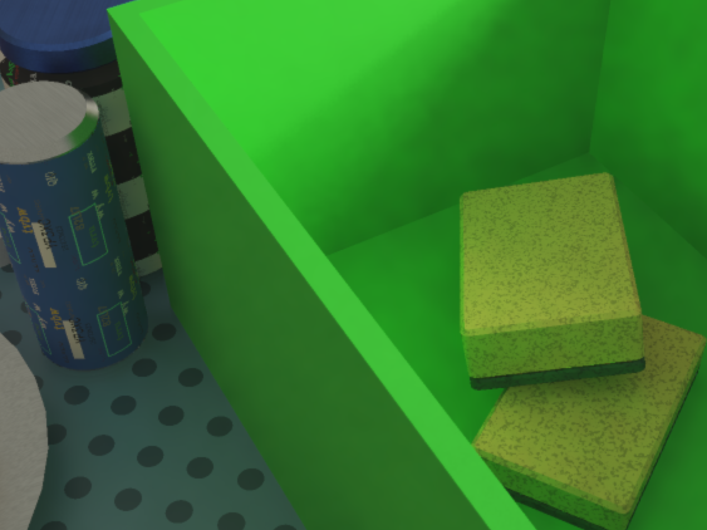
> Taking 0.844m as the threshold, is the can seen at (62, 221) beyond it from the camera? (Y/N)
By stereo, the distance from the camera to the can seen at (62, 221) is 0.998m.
Y
